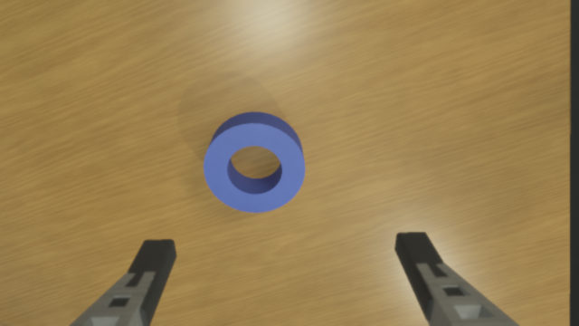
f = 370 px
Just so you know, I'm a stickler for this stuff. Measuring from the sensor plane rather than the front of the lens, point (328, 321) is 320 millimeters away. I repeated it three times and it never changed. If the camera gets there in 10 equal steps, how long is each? 32 millimeters
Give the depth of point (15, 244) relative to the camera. roughly 271 millimeters
